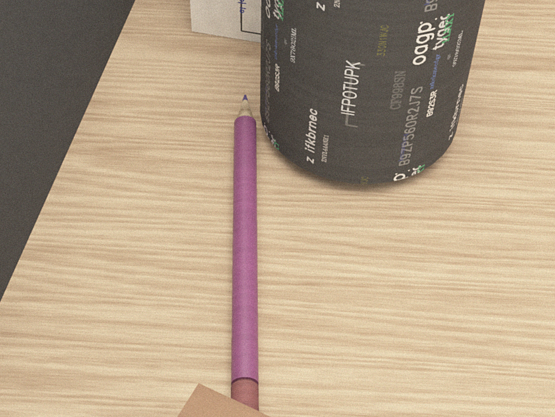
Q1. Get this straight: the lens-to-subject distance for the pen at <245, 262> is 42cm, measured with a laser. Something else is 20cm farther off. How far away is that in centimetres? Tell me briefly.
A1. That comes to 62cm.

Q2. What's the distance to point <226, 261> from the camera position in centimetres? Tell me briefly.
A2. Point <226, 261> sits 43.3cm from the camera.

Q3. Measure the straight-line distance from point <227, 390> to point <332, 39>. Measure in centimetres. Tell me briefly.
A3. Between point <227, 390> and point <332, 39>, the distance is 14.1cm.

